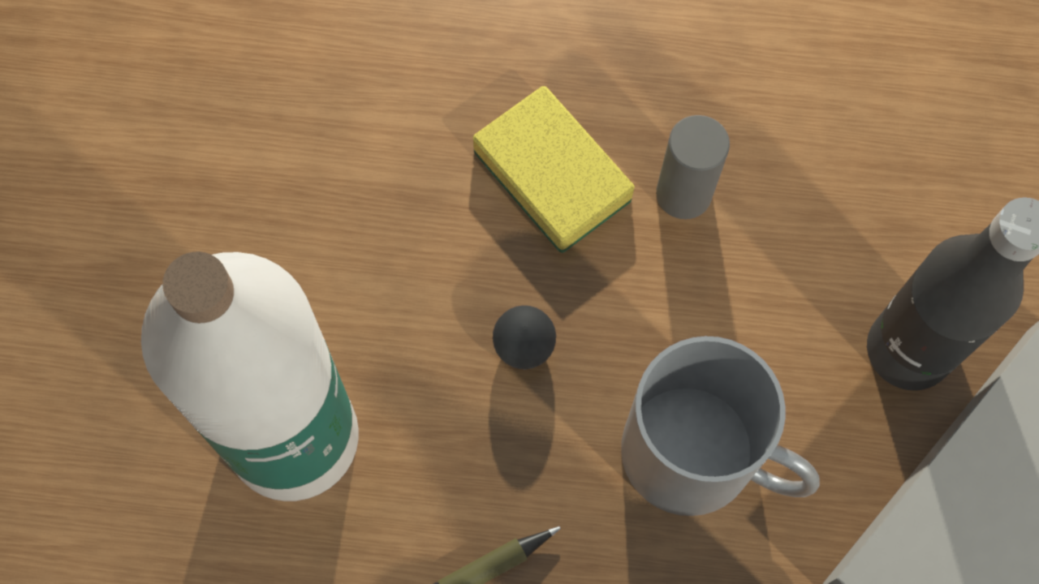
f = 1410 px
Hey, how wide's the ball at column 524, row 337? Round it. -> Probably around 4cm.
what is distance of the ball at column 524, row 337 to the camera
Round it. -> That's 92cm.
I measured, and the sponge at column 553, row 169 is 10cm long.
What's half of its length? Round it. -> That comes to 5cm.
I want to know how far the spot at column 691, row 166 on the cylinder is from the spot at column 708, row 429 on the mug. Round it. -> I get 17cm.
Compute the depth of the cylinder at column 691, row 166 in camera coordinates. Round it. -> Depth: 88cm.
